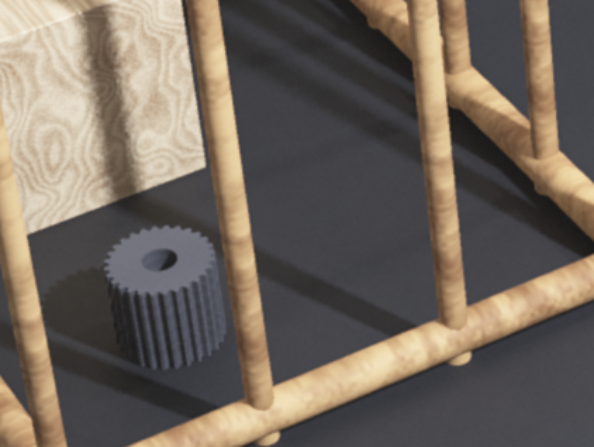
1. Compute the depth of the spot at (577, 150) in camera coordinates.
907 mm
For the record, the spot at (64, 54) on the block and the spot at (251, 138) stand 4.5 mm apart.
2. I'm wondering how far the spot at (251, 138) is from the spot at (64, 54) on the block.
It looks closer to 69 mm, so I'd double-check that 4.5 mm.
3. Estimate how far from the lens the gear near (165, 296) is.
841 mm
